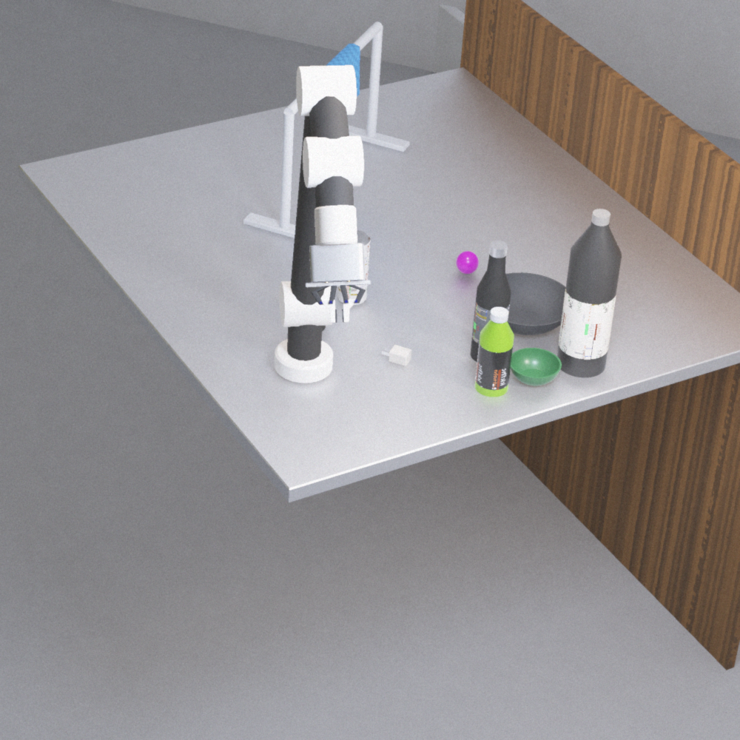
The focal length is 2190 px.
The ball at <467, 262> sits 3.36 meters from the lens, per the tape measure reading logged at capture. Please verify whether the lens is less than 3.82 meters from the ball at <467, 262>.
yes
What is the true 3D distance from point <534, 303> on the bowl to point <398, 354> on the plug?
about 0.27 meters
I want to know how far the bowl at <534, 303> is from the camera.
about 3.31 meters
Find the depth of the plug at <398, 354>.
about 3.16 meters
